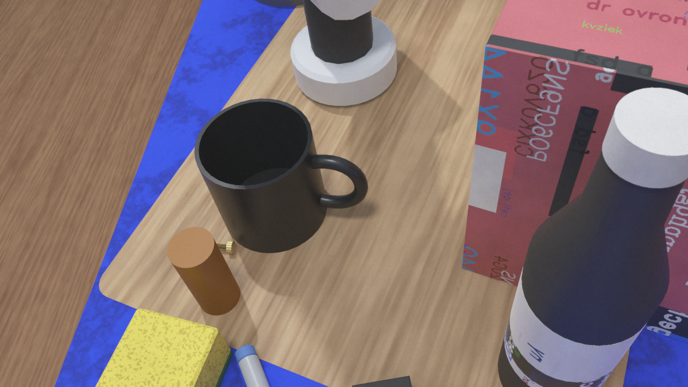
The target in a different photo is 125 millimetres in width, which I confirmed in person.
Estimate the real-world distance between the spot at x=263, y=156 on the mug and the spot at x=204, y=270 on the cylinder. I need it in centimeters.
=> Approximately 13.2 centimeters.
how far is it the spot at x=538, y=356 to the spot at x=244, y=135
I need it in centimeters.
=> Approximately 26.5 centimeters.
